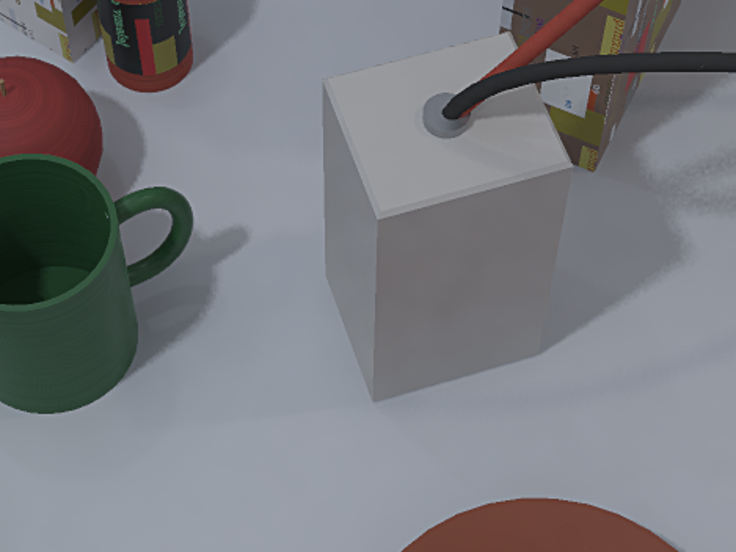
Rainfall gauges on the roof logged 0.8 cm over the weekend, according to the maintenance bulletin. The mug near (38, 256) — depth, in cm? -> 87.1
